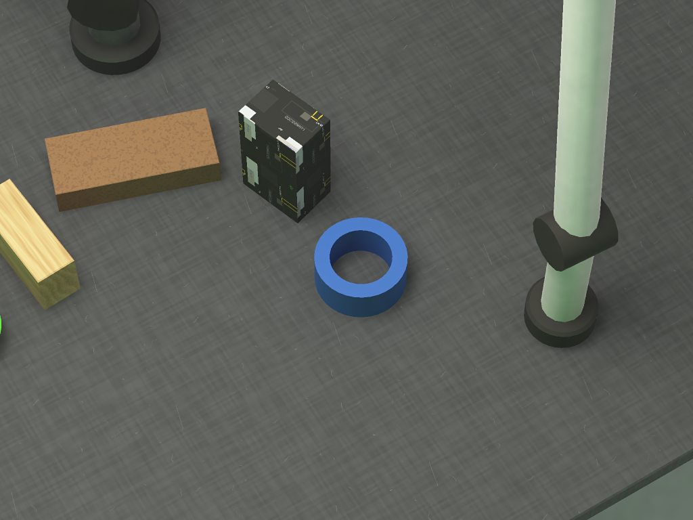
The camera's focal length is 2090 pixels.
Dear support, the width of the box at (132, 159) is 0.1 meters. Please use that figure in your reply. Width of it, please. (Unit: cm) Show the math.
Actual size = 10.0 cm (given)
So the width is 10.0 cm.
